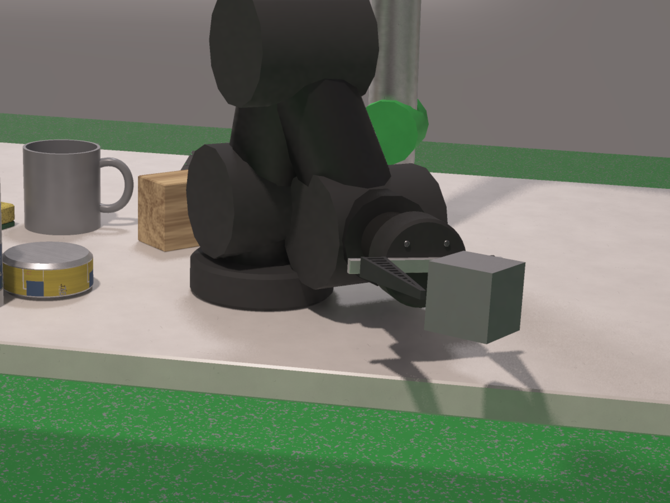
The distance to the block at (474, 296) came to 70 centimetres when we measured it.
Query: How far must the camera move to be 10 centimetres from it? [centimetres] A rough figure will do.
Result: 60
